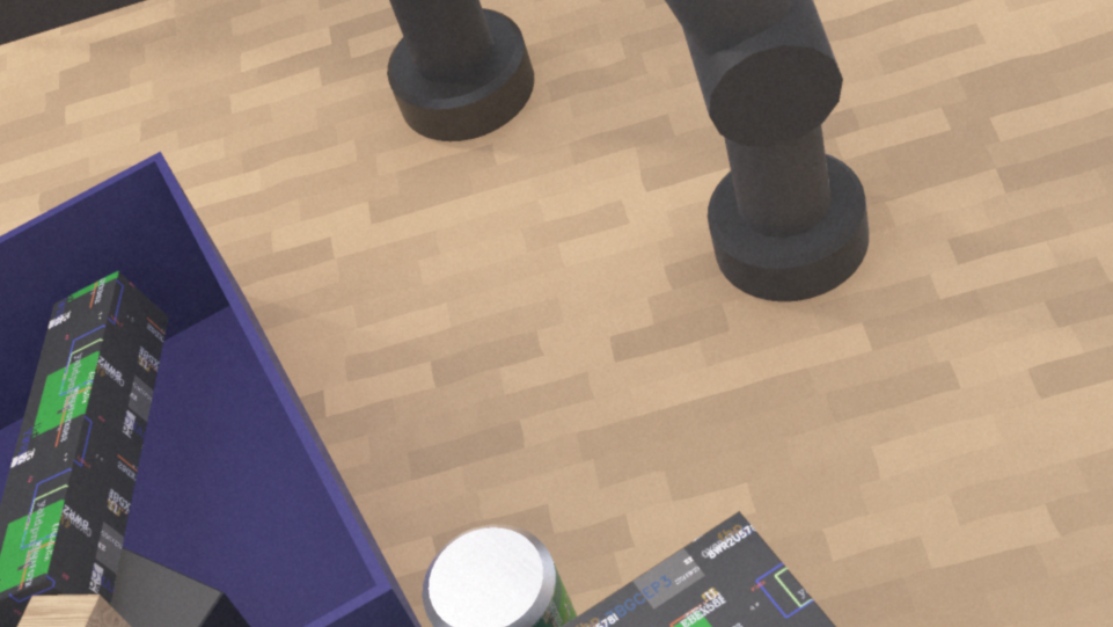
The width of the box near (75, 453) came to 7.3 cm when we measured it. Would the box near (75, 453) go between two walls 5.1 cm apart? No.
